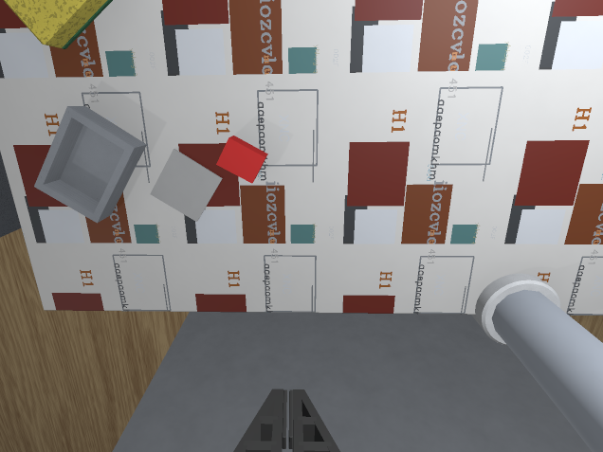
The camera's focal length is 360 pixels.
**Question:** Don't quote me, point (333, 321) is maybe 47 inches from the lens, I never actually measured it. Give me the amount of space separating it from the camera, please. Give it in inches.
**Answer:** Looks like 40.5 inches.

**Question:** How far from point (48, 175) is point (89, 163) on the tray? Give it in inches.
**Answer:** I get 1.6 inches.

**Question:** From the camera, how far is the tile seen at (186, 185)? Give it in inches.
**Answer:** Close to 15.6 inches.

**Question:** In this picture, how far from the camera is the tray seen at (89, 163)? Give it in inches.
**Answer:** About 15.3 inches.

